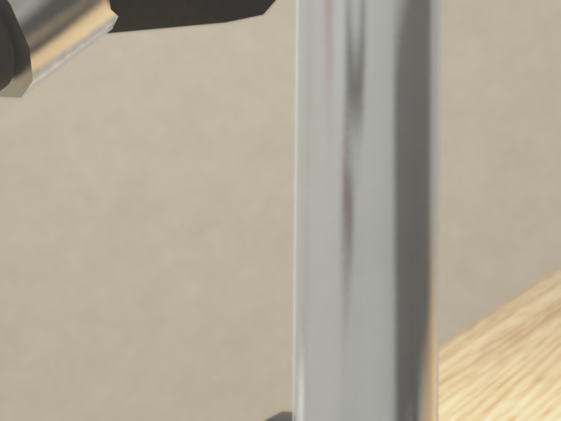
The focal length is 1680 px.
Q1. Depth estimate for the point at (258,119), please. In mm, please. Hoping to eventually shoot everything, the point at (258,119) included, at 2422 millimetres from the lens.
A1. 2927 millimetres

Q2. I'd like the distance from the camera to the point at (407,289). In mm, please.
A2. 780 millimetres

